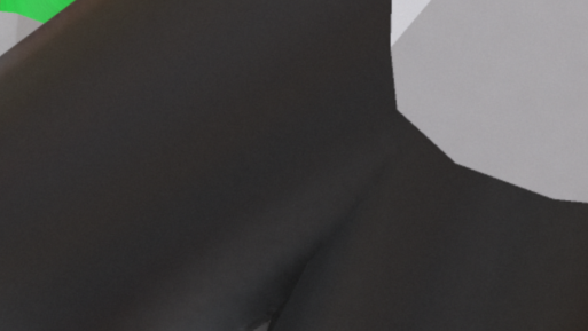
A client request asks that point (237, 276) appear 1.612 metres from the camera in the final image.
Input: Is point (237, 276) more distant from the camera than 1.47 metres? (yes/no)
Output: No
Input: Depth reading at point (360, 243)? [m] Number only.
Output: 0.973
